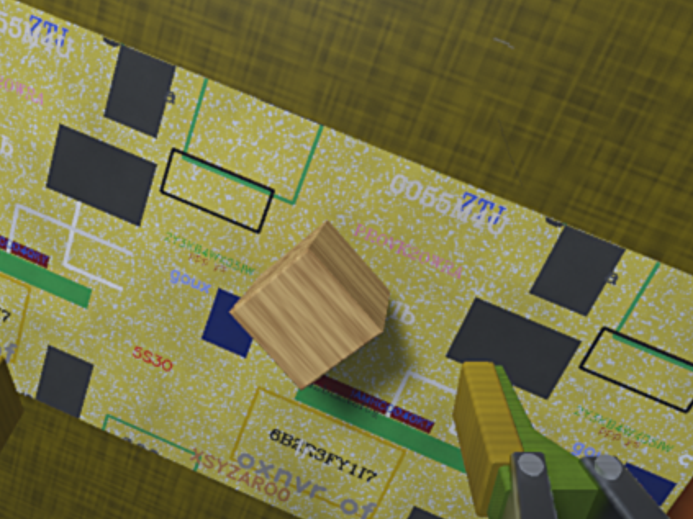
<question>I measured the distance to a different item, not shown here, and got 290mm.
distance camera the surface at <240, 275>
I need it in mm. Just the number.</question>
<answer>286</answer>
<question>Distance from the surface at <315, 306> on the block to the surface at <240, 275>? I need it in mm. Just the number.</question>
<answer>67</answer>
